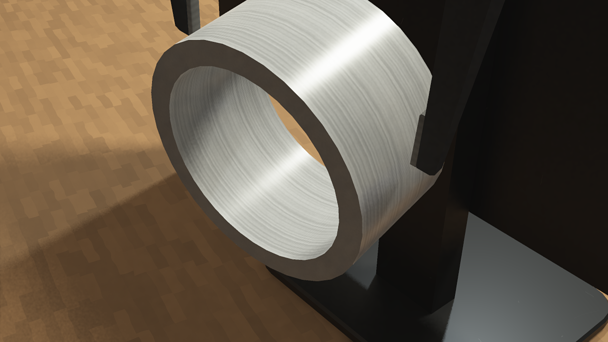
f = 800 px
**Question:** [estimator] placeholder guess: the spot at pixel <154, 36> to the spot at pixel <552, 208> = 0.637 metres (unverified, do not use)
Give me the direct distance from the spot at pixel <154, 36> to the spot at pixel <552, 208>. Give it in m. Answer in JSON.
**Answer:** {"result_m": 0.606}

